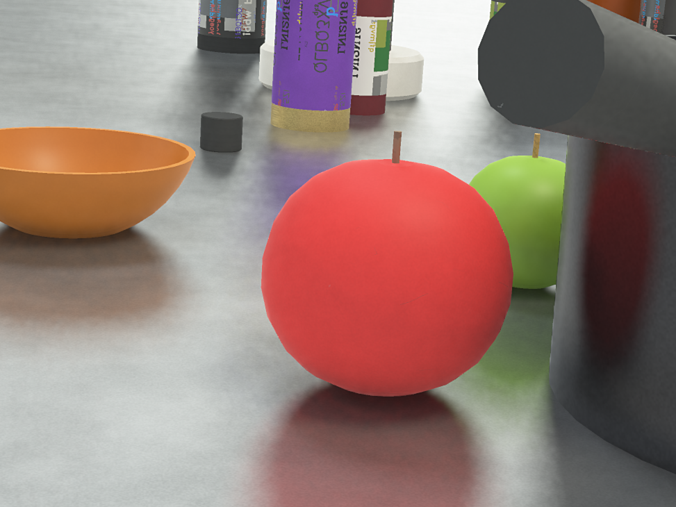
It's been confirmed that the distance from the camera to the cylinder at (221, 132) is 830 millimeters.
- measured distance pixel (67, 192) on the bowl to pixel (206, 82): 560 millimeters
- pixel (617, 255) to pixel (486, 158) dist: 473 millimeters
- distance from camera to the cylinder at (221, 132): 830 millimeters
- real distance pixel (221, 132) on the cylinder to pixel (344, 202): 426 millimeters
